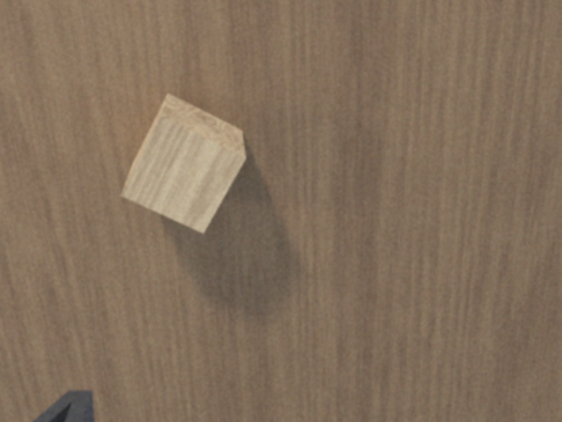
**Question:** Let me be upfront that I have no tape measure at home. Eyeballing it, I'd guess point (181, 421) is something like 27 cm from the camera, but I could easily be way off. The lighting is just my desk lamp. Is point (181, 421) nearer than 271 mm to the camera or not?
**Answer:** no

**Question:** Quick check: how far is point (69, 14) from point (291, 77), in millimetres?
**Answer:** 106 mm

